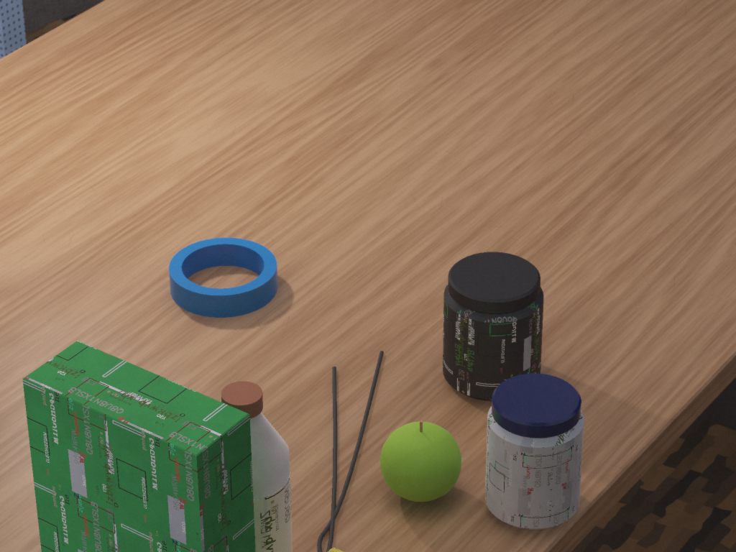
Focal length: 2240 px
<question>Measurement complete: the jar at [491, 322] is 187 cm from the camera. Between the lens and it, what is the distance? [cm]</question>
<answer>187 cm</answer>
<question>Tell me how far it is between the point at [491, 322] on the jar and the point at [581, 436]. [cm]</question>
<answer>About 16 cm</answer>
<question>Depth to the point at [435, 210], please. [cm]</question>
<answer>About 219 cm</answer>
